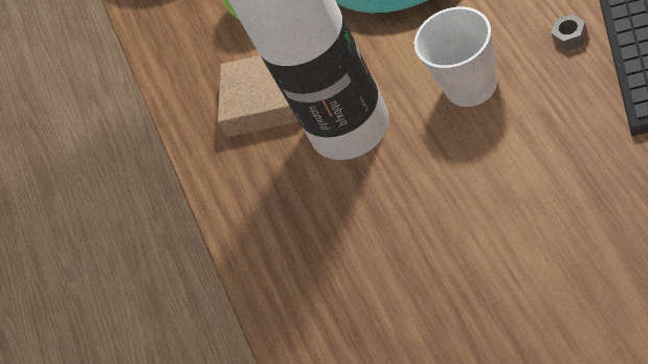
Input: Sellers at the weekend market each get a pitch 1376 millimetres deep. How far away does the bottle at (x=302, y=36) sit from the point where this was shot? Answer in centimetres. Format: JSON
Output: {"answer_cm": 118.4}
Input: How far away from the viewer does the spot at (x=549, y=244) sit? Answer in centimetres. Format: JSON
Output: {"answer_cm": 119}
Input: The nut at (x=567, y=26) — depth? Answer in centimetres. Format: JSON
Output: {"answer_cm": 132.4}
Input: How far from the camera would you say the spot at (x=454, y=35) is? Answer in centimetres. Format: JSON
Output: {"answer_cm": 131.4}
